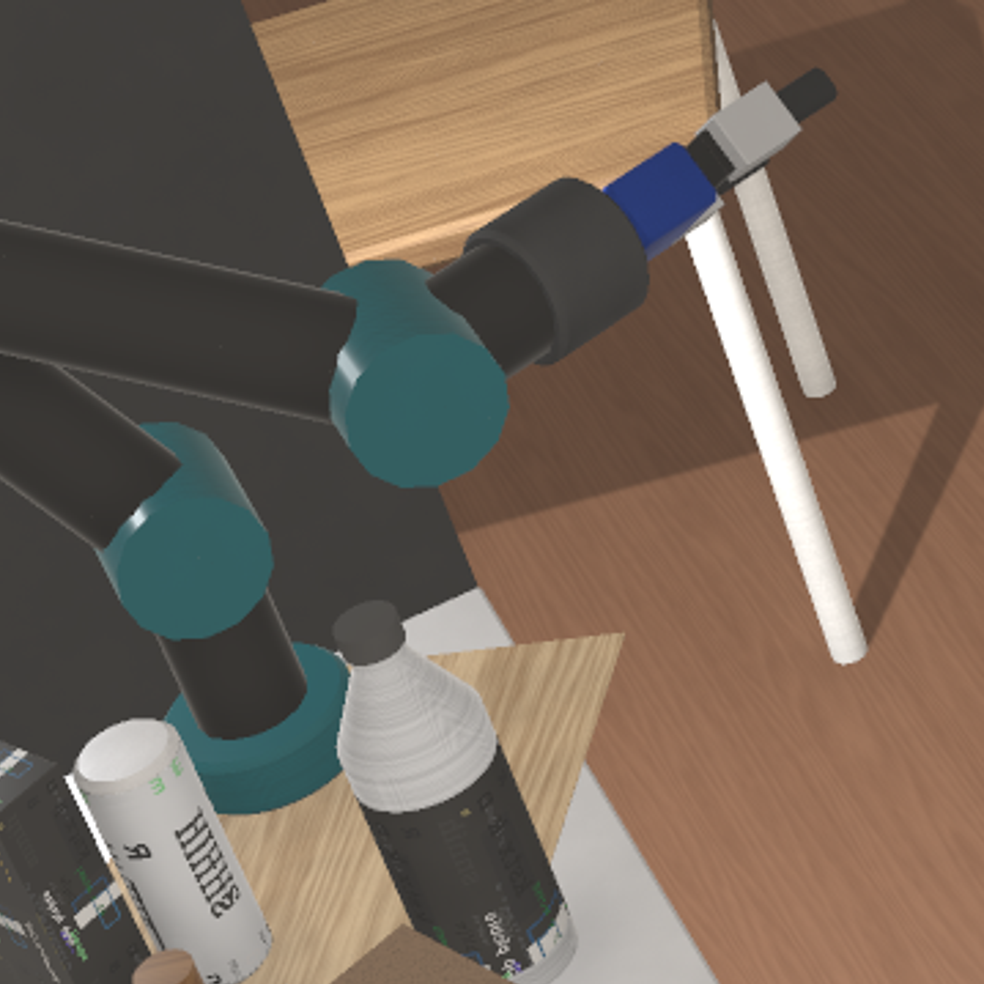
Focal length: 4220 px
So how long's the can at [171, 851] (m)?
roughly 0.14 m

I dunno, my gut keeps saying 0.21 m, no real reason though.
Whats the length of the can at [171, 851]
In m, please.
roughly 0.14 m

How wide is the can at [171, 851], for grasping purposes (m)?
roughly 0.05 m

